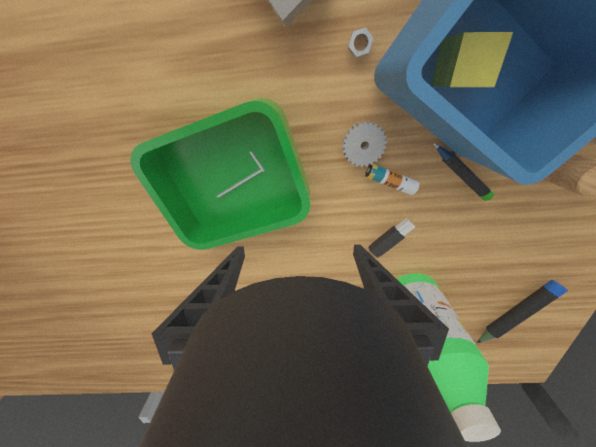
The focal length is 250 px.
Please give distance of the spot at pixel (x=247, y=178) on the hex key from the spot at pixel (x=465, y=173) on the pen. Roughly 8.1 in.
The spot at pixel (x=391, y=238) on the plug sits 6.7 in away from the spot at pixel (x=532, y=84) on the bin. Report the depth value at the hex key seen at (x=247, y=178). Roughly 9.5 in.
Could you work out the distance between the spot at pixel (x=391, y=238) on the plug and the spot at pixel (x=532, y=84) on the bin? 6.7 in.
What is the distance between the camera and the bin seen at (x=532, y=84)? Roughly 7.8 in.
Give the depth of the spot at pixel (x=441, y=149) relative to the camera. Roughly 8.7 in.
